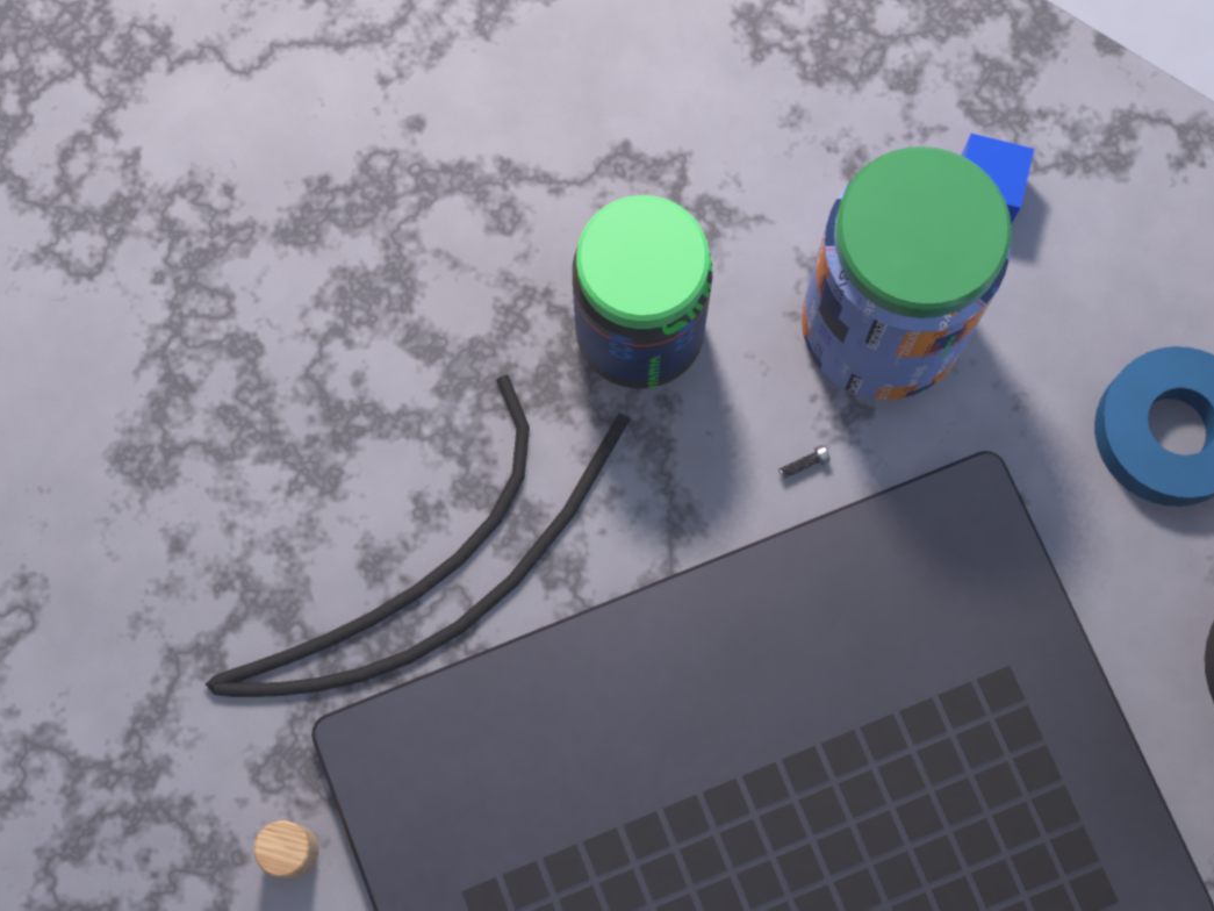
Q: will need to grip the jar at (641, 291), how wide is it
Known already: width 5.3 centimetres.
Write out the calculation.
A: True span ≈ 5.3 cm, as given
There's nothing to calculate: the width is 5.3 cm.
